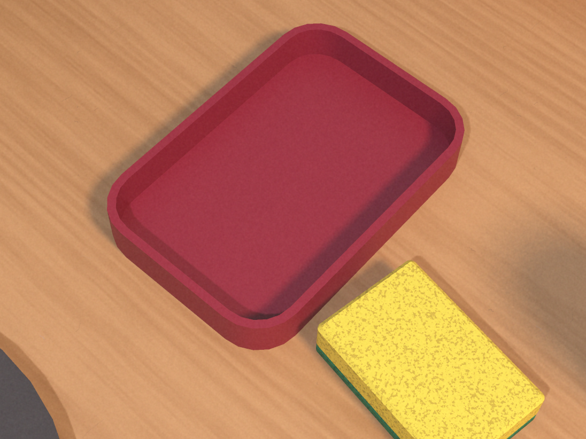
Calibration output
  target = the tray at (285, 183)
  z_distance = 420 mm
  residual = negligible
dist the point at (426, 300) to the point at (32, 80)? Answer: Approximately 182 mm
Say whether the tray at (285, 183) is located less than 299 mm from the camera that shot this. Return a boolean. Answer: False
